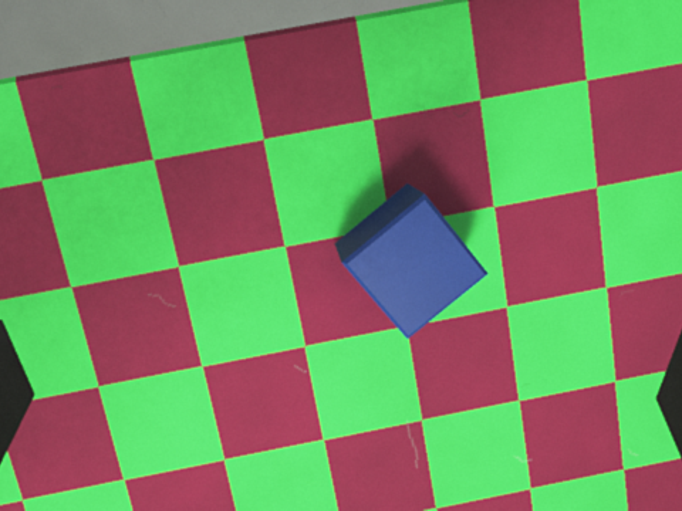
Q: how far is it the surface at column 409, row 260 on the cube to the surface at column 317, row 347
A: 2.4 inches
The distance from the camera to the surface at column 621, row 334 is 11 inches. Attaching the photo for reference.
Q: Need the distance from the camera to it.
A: 11 inches
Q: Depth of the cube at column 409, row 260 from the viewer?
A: 9 inches
